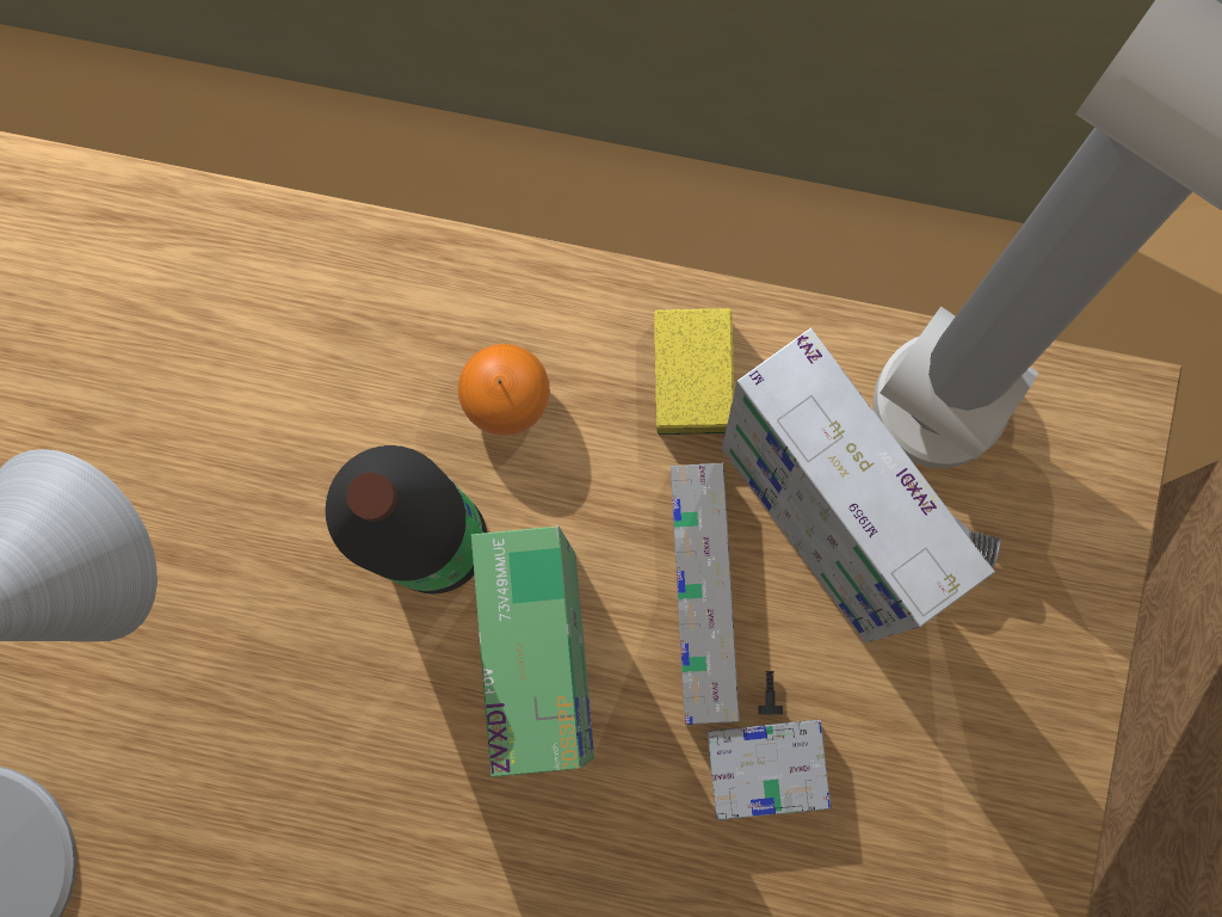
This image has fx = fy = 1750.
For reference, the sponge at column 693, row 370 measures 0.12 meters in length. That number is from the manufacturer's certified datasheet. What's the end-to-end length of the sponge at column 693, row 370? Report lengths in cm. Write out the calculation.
Actual span = 12.0 cm (as stated)
So the length is 12.0 cm.
